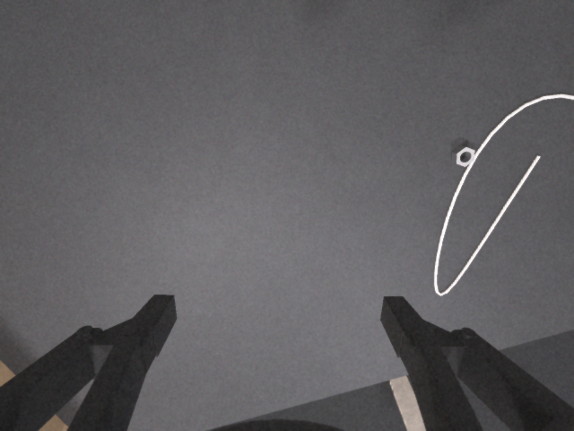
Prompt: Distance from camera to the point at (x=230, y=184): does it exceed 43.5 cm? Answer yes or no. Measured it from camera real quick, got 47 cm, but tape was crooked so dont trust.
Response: No

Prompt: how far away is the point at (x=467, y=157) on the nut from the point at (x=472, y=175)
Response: 2.6 cm

